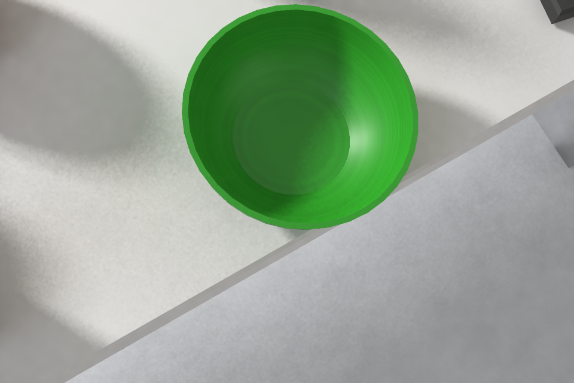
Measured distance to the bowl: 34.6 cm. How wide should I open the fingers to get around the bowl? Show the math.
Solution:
Distance from the camera = 34.6 cm (given)
Endpoints: (217, 33), (383, 200)
Apparent span = sqrt((383 - 217)^2 + (200 - 33)^2) = 235 px
Focal length: about 960 px
True span = distance from the camera * apparent span / focal length = 34.6 * 235 / 960 = 8.5 cm
